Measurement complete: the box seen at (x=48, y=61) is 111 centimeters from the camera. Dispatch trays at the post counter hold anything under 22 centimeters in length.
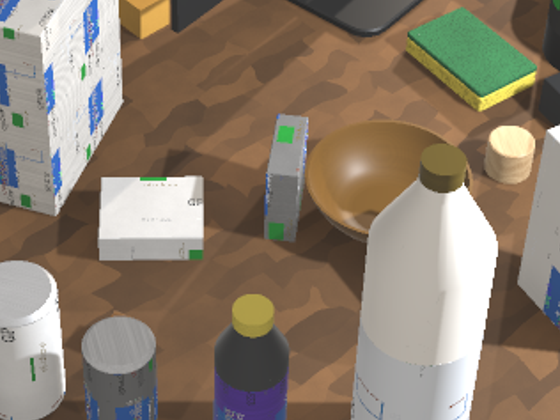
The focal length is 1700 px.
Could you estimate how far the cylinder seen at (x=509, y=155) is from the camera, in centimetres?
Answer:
122 centimeters.
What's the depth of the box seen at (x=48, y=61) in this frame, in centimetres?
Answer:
According to the information above, 111 centimeters.
